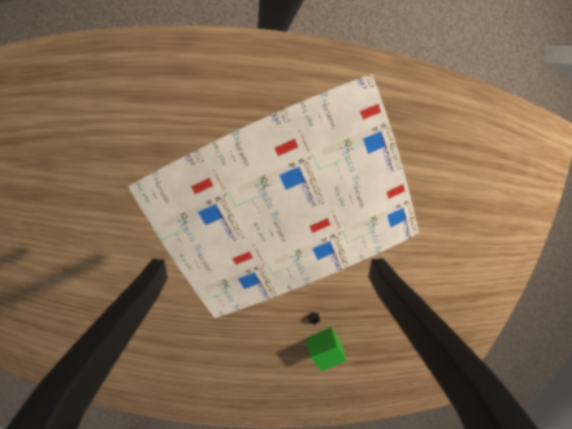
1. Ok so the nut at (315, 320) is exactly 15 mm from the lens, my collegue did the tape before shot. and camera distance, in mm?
It looks closer to 407 mm, so I'd double-check that 15 mm.
